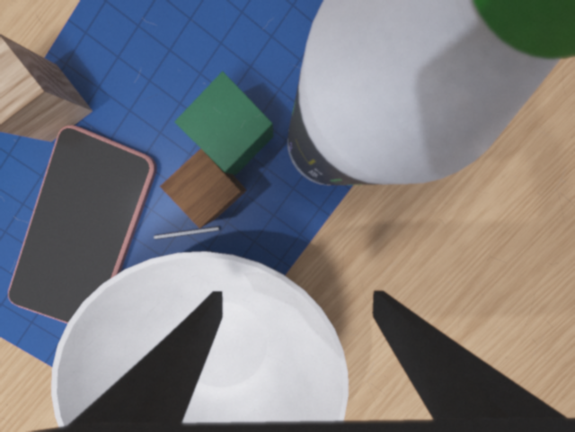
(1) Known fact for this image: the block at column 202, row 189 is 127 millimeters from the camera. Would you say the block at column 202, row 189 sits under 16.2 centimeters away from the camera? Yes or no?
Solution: yes
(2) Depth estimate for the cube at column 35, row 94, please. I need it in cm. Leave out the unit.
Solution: 11.7
